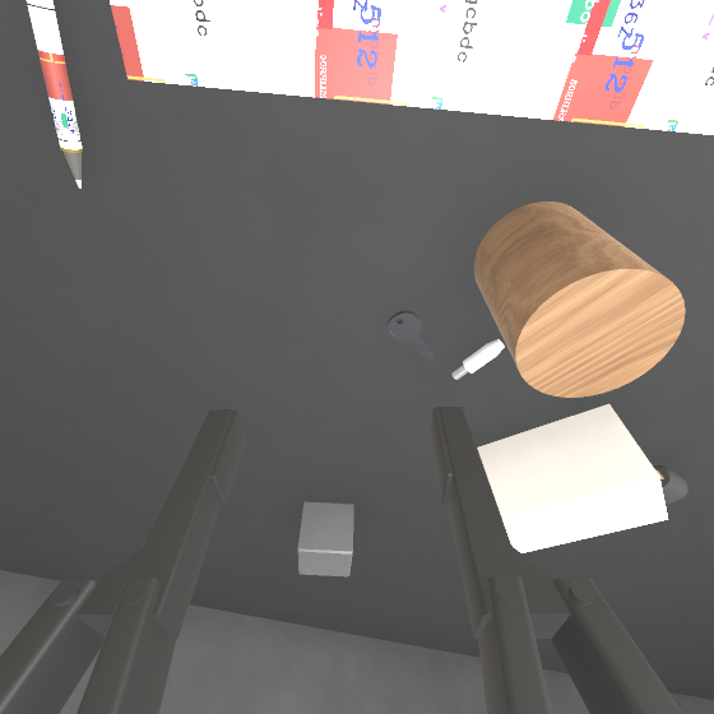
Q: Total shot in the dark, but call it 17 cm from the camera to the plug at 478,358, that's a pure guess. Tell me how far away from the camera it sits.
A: The camera is 23.5 cm from the plug at 478,358.
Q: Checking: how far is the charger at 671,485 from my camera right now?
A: It's roughly 29.3 cm from the lens.
